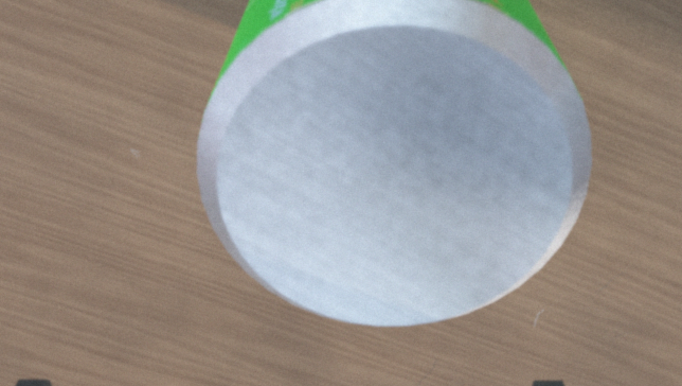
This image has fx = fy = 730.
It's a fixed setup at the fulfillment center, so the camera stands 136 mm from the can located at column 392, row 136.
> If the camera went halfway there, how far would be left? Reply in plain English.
That would be 68 mm.
